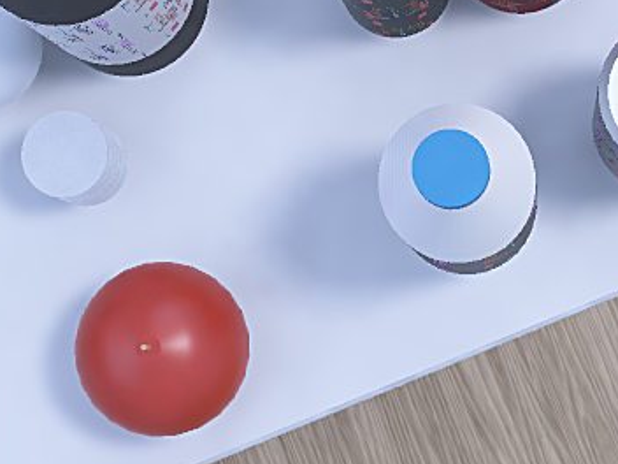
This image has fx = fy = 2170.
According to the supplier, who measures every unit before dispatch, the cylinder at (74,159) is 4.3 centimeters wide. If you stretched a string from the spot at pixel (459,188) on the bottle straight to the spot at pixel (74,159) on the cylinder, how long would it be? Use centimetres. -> 26.6
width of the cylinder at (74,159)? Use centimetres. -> 4.3
